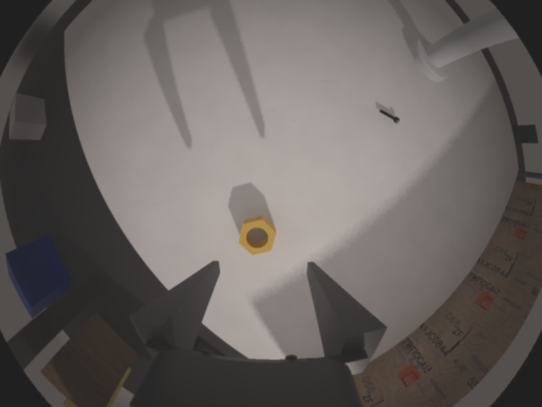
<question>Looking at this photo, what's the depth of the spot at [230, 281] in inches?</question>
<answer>9.2 in.</answer>
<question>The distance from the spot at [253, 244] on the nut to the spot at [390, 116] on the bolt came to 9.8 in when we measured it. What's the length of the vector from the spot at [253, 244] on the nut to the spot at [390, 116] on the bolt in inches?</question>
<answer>9.8 in.</answer>
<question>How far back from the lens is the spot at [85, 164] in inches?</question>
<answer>32.8 in.</answer>
